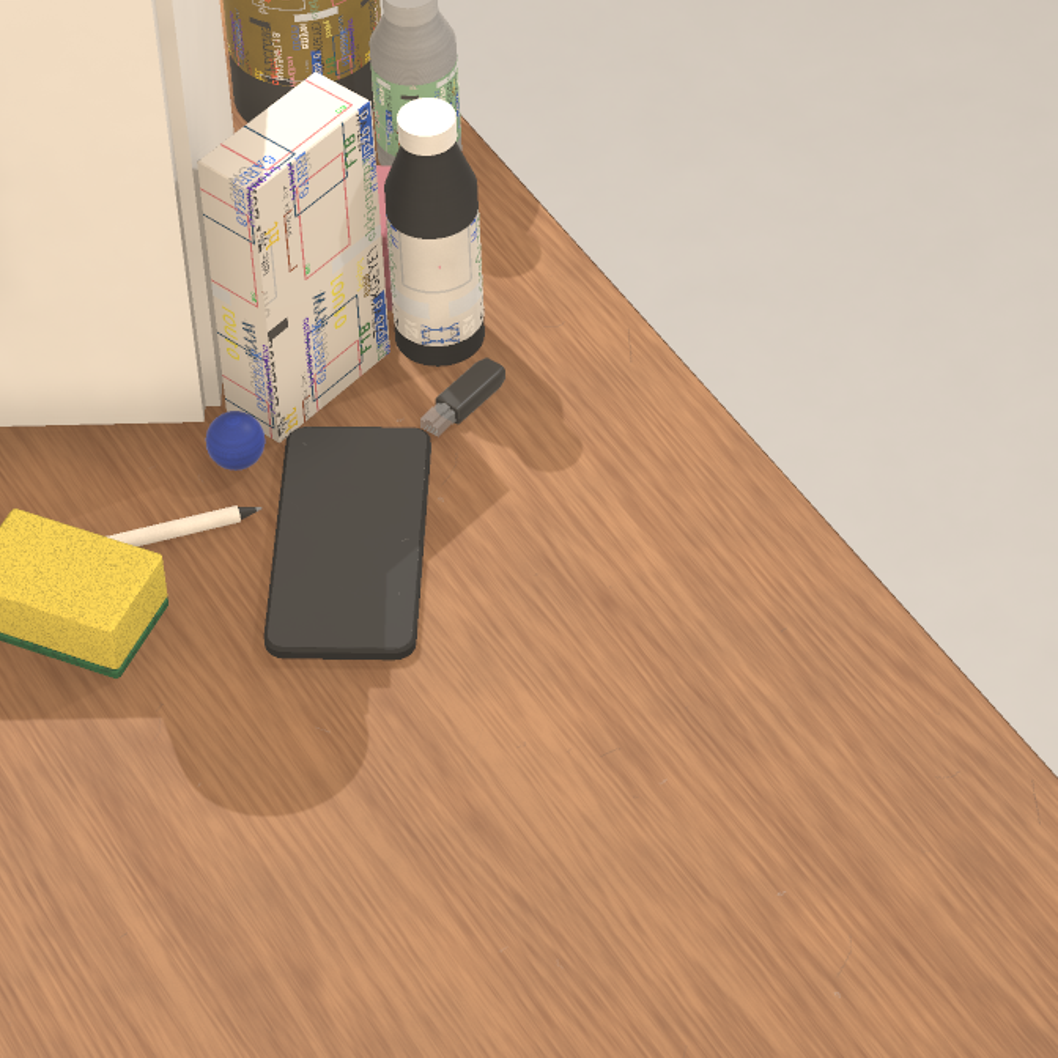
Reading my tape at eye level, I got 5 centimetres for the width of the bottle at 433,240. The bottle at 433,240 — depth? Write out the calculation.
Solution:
True size ≈ 5.0 cm (as stated)
Endpoints: (388, 234), (479, 229)
Size in pixels = √((479 − 388)² + (234 − 229)²) = 91 px
Focal length ≈ 3860 px
Depth = focal length × true size / size in pixels = 3860 × 5.0 / 91 = 212.1 cm
